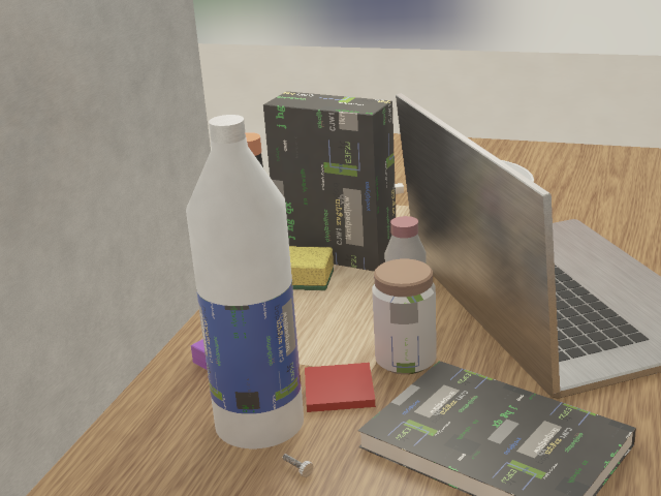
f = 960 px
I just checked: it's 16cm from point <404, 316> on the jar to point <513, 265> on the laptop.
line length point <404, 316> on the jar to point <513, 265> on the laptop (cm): 16
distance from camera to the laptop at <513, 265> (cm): 126.1
